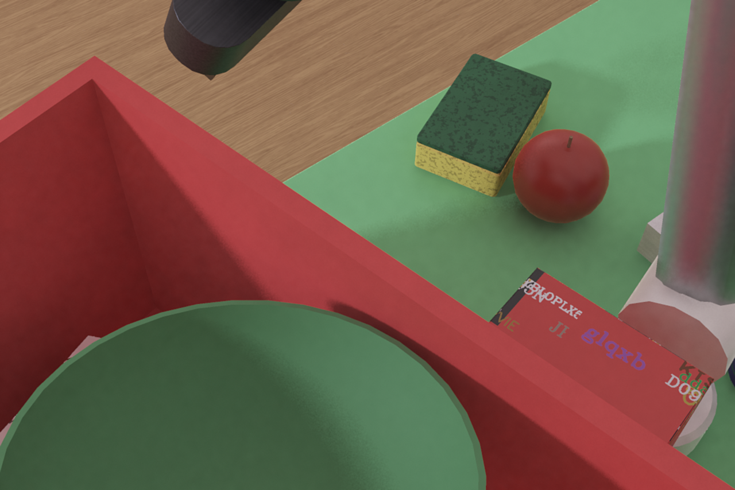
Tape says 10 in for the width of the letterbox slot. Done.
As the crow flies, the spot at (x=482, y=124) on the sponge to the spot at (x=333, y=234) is 13 in.
